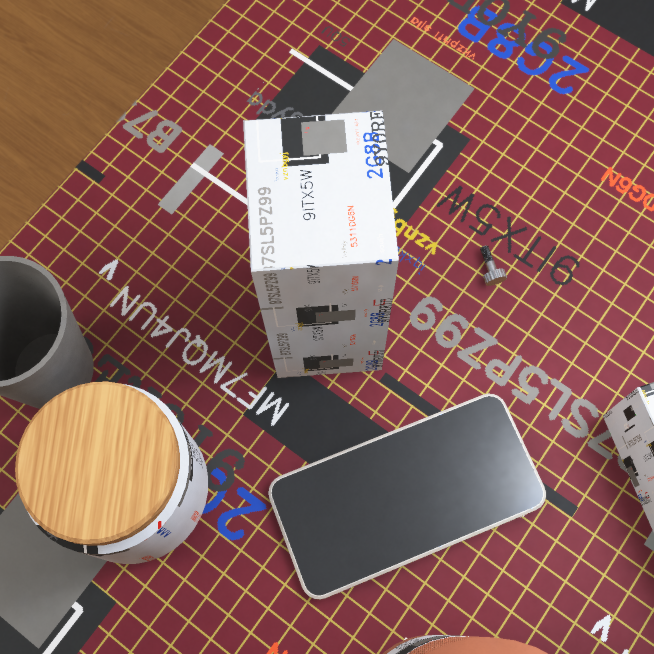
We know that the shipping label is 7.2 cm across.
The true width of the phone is 7.4 cm.
